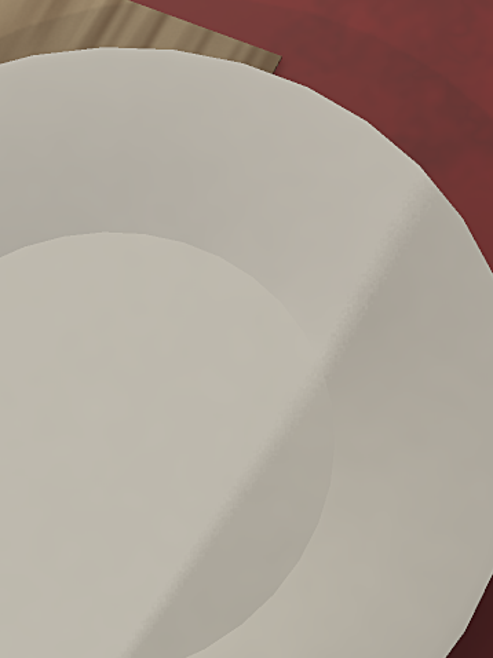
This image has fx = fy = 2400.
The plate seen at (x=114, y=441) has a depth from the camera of 0.502 m.
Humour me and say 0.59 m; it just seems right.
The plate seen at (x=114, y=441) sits 0.502 m from the camera.
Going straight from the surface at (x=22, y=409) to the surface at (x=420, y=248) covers 0.09 m.
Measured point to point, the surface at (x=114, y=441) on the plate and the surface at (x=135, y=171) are 0.062 m apart.
